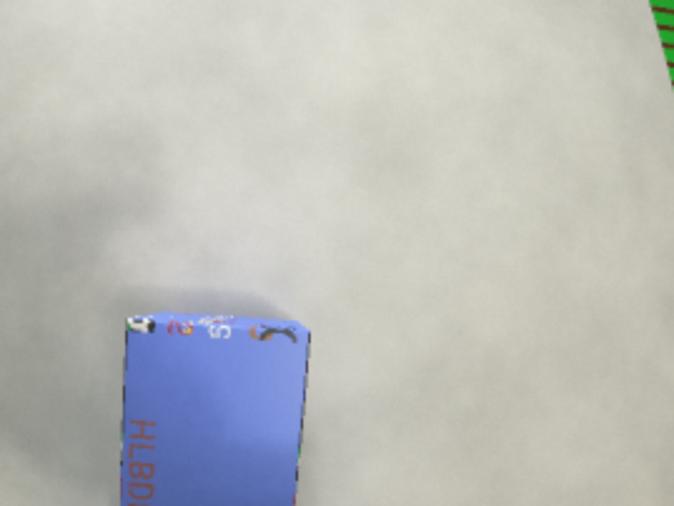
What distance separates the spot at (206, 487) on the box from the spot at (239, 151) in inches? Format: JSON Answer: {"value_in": 5.8}
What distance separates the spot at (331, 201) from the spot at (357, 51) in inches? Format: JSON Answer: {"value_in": 2.9}
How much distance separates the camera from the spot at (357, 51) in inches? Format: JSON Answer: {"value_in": 10.7}
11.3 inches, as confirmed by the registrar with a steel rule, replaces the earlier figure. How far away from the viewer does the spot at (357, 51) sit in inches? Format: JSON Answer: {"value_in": 11.3}
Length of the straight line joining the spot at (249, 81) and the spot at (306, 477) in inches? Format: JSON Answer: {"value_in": 7.5}
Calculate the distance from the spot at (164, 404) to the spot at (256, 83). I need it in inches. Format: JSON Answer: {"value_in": 6.4}
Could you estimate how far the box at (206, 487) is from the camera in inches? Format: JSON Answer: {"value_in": 7.3}
